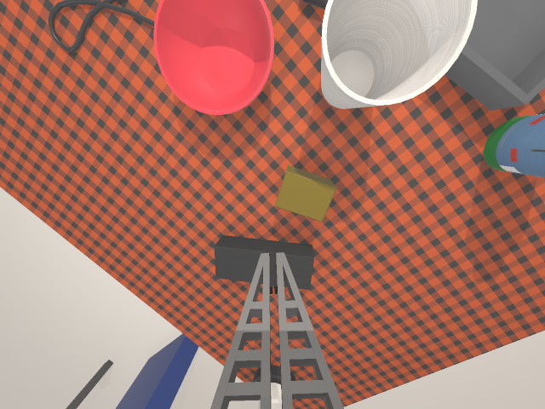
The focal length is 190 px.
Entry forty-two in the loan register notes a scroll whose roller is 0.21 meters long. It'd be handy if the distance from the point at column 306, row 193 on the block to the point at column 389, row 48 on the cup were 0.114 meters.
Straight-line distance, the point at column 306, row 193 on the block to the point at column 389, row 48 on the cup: 0.155 meters.
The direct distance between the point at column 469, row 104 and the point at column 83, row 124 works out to 0.492 meters.
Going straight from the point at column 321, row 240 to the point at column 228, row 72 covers 0.252 meters.
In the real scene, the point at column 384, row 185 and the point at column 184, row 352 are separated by 1.631 meters, point to point.
